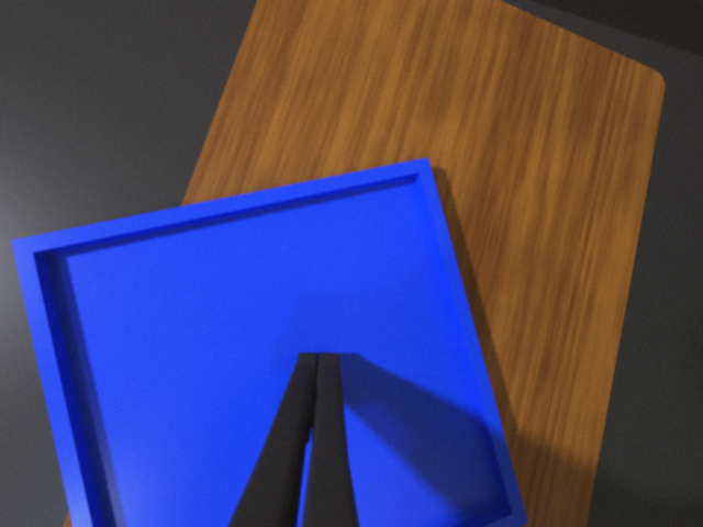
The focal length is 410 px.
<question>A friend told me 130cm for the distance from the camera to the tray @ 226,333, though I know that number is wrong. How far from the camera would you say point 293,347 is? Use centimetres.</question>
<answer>16.5cm</answer>
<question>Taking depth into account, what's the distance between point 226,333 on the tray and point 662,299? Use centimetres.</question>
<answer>21.2cm</answer>
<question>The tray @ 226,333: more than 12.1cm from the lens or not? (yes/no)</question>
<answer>yes</answer>
